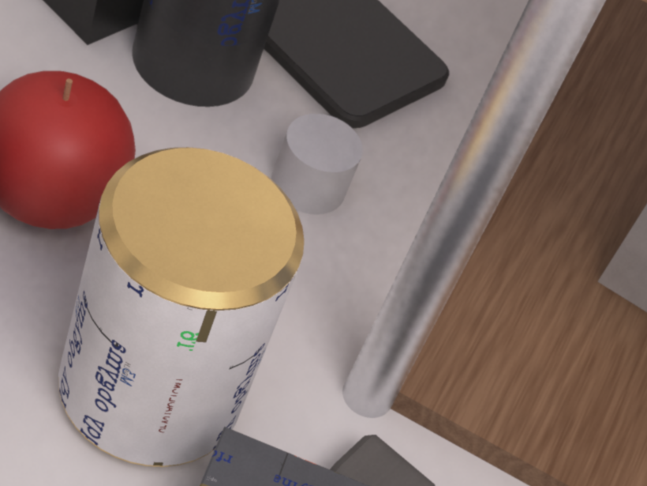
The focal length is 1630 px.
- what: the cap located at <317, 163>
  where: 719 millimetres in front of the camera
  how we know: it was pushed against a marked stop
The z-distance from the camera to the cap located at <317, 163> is 719 millimetres.
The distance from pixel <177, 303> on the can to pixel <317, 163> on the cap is 183 millimetres.
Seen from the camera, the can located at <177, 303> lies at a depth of 551 millimetres.
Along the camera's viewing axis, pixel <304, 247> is 725 millimetres out.
